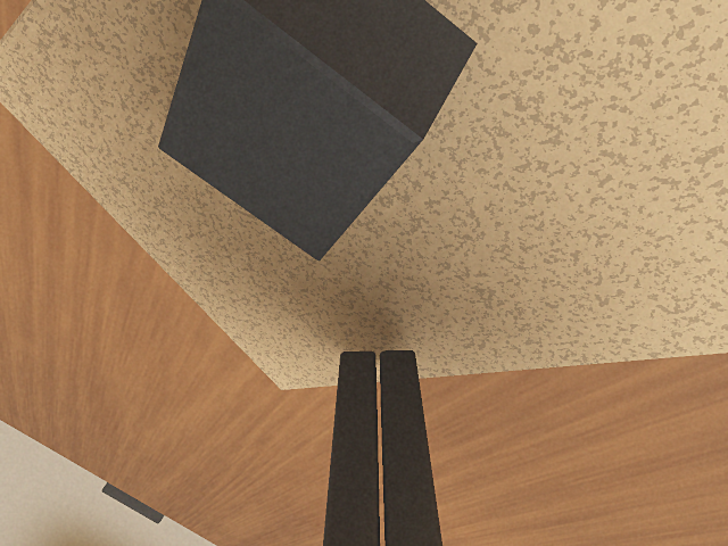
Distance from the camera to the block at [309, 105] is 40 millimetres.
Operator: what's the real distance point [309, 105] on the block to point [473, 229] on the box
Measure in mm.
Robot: 32 millimetres
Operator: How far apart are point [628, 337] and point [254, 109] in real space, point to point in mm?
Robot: 53 millimetres
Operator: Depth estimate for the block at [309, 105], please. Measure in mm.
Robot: 40 millimetres
